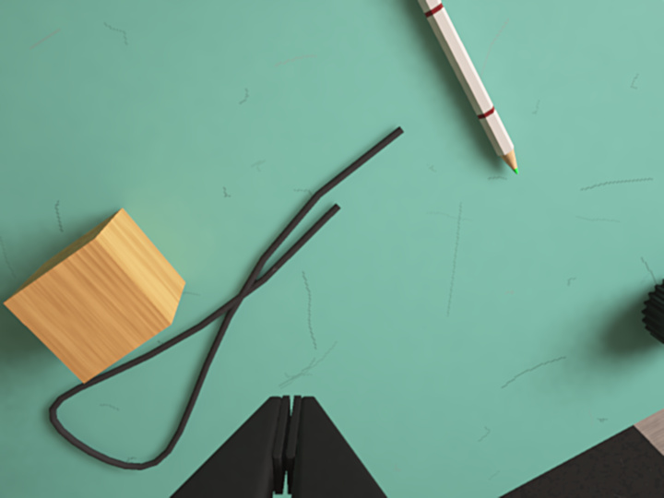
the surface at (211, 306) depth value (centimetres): 24.5
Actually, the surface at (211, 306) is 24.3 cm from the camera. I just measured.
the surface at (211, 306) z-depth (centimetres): 24.3
